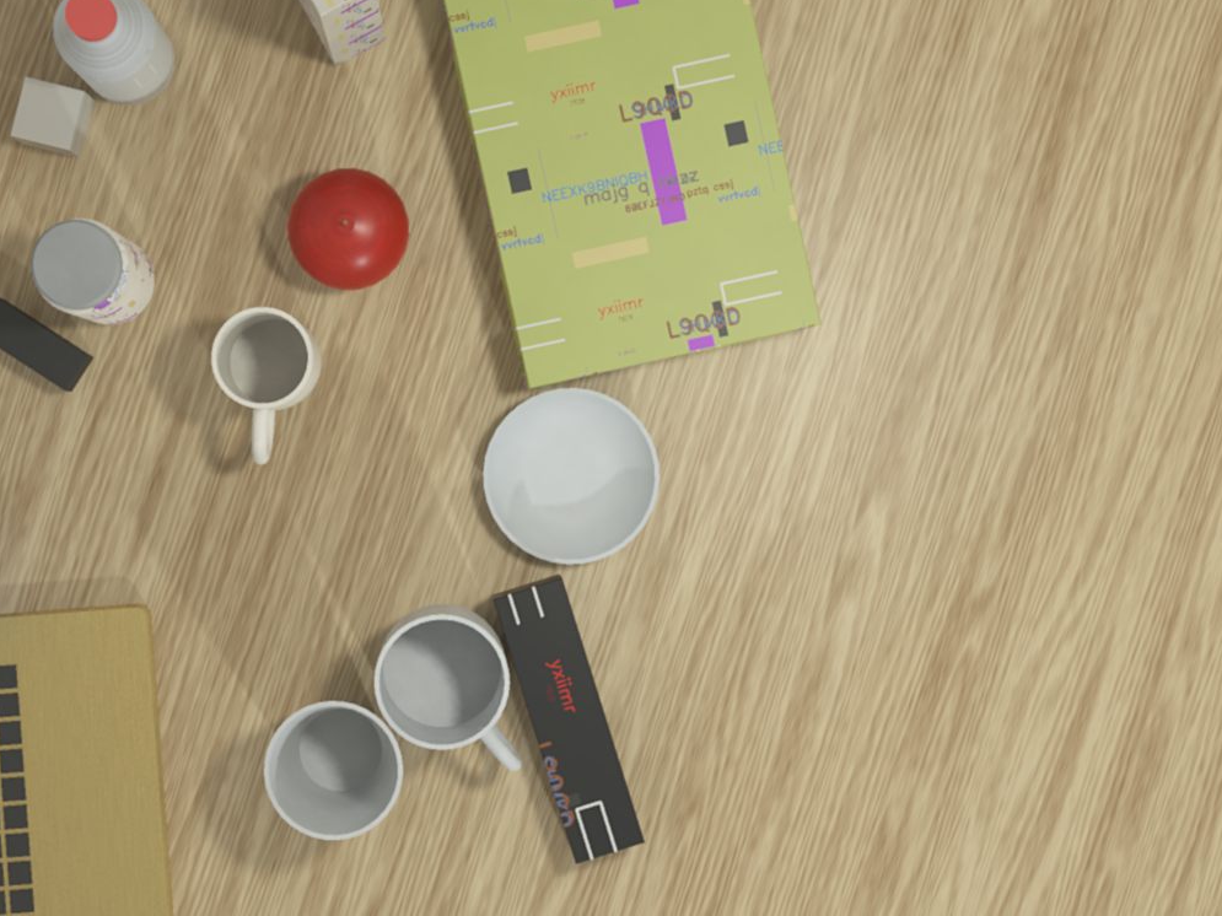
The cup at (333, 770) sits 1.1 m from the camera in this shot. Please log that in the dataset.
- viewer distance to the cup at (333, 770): 1.1 m
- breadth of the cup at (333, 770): 0.07 m
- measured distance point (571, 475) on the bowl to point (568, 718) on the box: 0.12 m
